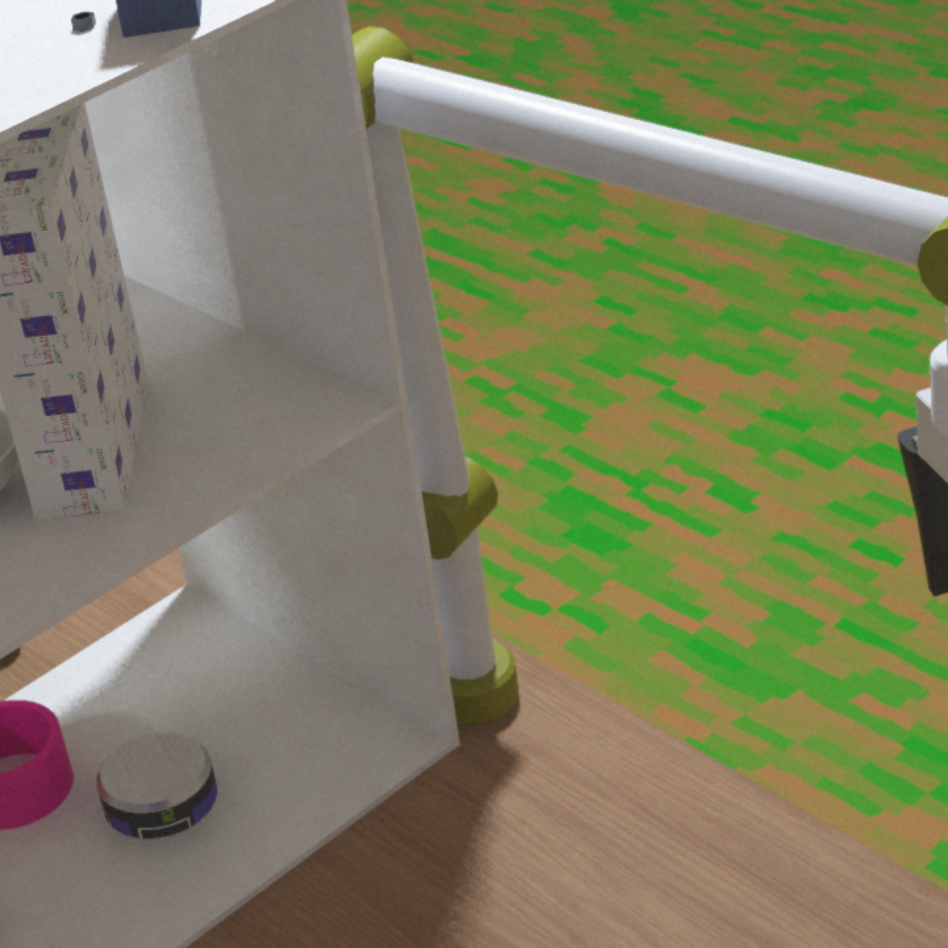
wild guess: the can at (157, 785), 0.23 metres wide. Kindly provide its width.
around 0.08 metres

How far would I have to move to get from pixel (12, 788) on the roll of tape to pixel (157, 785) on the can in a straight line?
around 0.11 metres

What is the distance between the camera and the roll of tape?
around 1.59 metres

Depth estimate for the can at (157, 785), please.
around 1.58 metres

